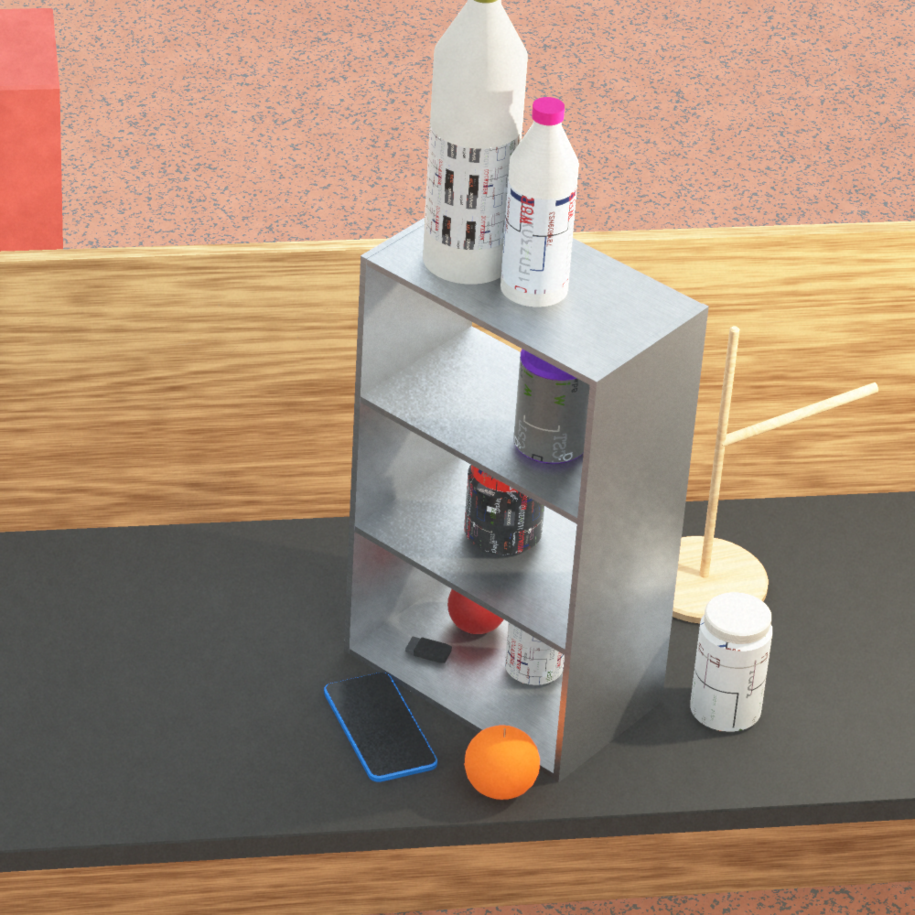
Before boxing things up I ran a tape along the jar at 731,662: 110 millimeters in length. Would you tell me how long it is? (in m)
0.11 m
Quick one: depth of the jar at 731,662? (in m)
about 2.62 m
